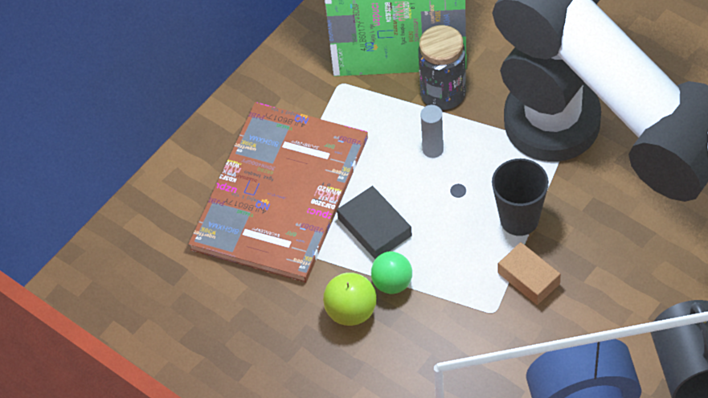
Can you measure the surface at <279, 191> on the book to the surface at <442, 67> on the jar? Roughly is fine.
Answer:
Approximately 27 centimeters.
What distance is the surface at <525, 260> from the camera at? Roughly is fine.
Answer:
I'd estimate 247 centimeters.
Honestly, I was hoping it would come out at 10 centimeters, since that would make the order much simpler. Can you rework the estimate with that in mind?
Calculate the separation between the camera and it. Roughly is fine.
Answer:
The camera is 247 centimeters from the surface at <525, 260>.
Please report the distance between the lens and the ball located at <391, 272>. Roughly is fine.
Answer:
The depth is 244 centimeters.
